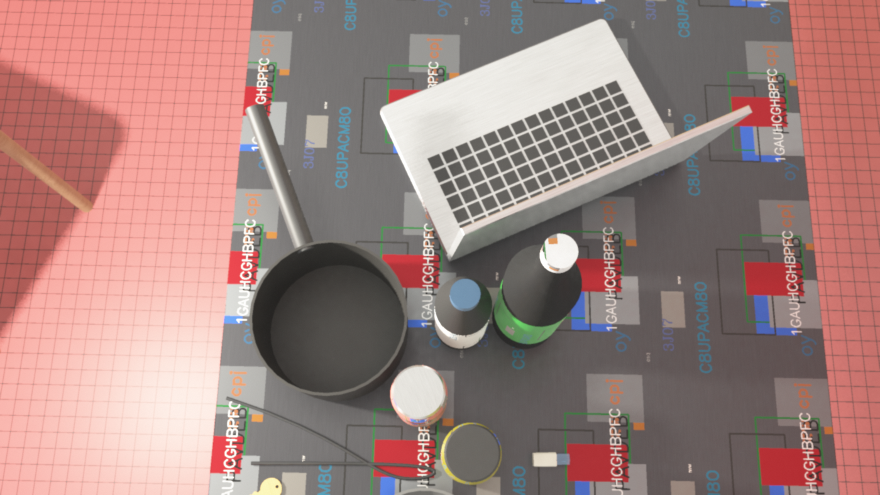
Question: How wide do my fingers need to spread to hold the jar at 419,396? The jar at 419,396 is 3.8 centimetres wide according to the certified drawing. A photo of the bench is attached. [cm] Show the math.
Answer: Actual size = 3.8 cm, as given
So the width is 3.8 cm.
